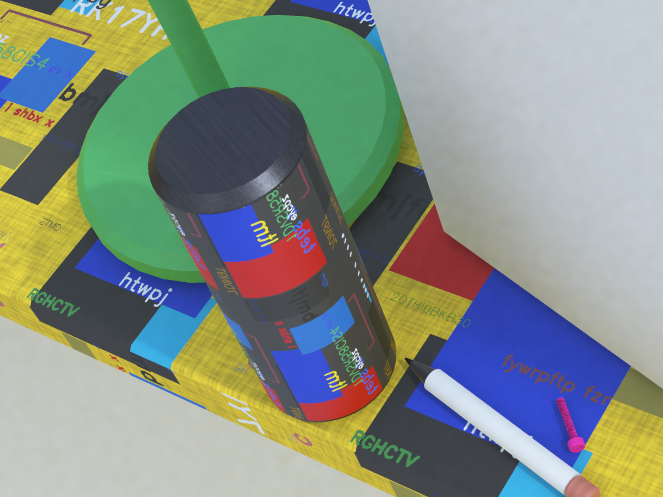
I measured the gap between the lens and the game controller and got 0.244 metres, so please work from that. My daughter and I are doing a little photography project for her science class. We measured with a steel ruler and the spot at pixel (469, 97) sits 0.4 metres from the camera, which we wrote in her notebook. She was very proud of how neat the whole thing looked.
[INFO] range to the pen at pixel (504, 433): 0.431 metres
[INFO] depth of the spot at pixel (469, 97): 0.4 metres
